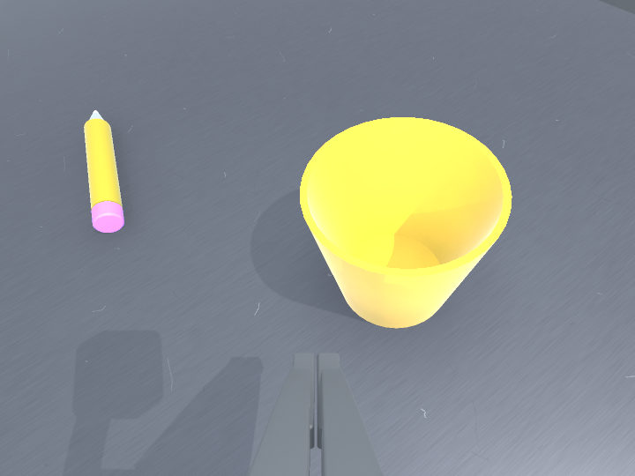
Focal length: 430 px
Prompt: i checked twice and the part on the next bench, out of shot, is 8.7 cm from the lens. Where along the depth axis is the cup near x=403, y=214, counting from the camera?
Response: 23.4 cm

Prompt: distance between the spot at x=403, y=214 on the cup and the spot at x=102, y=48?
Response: 34.4 cm

